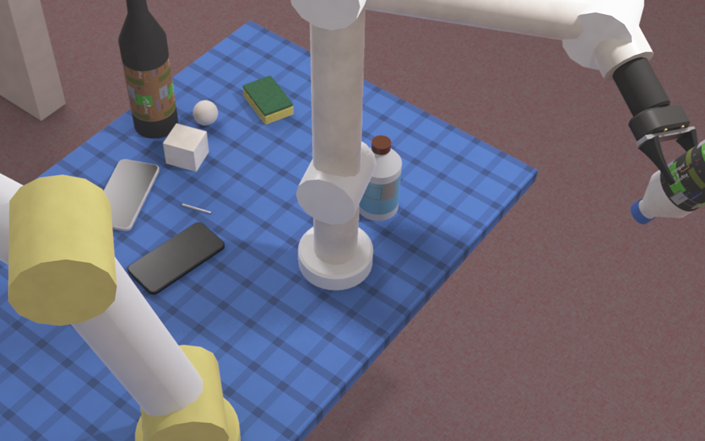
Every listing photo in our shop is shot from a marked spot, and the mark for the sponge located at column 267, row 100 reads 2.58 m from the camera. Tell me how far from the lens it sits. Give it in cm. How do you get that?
Distance ≈ 258.0 cm, as given
So the depth is 258.0 cm.
